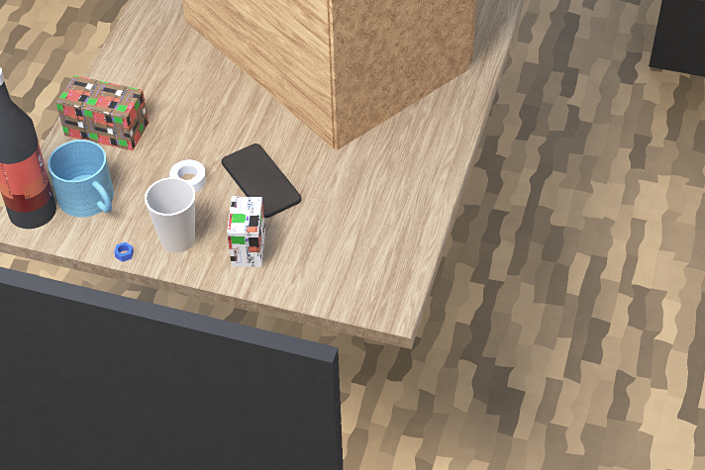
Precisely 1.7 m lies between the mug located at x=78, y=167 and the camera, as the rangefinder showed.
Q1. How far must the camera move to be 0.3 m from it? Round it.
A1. 1.4 m

